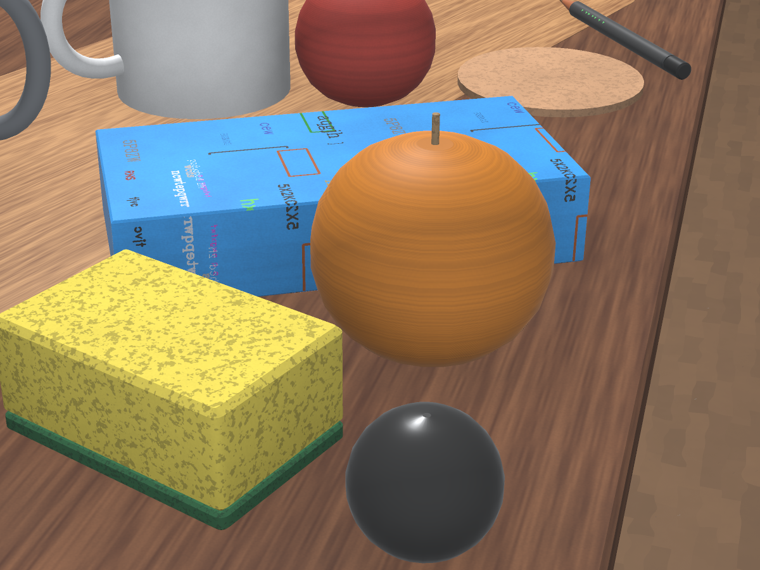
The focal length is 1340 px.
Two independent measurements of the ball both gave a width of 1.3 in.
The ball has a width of 1.3 in.
